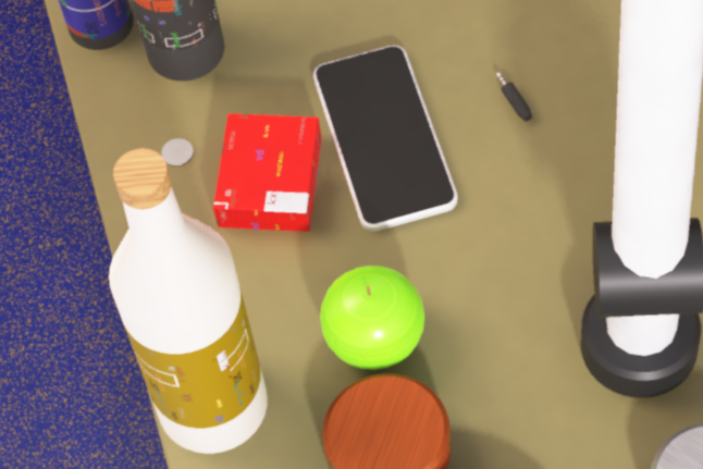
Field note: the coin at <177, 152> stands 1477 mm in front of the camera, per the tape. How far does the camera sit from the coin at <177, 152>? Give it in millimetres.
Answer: 1477
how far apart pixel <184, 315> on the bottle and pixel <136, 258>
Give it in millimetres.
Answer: 48
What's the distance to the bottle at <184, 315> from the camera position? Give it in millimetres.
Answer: 1190
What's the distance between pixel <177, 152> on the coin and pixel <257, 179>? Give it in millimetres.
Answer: 80
